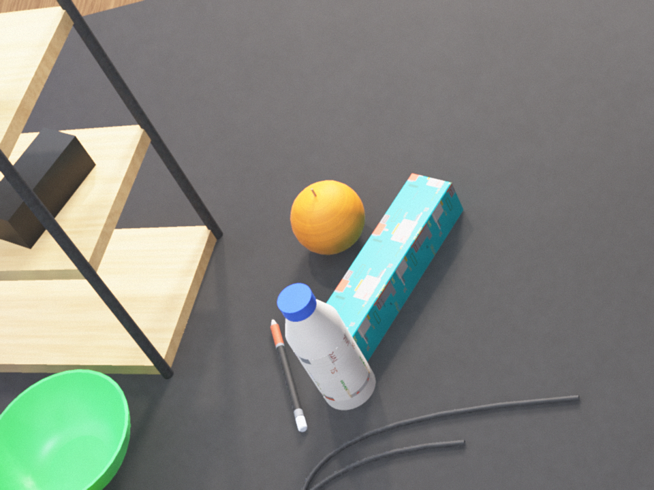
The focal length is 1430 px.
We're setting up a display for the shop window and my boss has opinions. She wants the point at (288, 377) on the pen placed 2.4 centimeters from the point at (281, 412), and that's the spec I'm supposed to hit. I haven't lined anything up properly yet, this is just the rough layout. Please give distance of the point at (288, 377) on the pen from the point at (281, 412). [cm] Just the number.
3.3
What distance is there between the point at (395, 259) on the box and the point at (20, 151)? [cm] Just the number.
38.3
